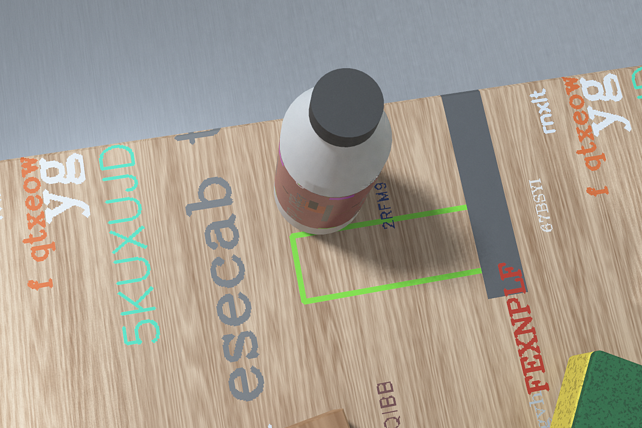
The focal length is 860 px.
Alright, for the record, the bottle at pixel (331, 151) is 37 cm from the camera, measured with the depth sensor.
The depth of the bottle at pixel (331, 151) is 37 cm.
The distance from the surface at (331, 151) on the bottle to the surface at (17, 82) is 118 cm.
